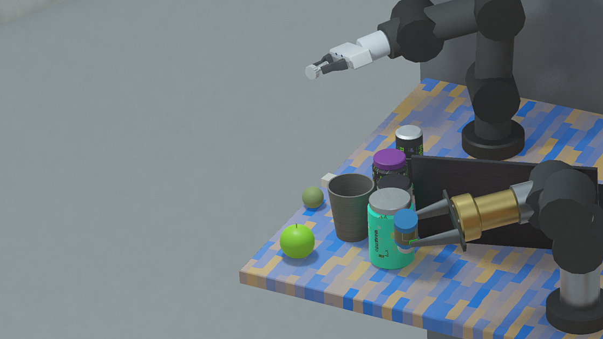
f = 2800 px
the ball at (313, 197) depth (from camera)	541 cm
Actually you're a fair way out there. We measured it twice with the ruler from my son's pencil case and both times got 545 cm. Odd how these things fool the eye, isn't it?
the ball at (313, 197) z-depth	545 cm
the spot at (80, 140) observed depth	760 cm
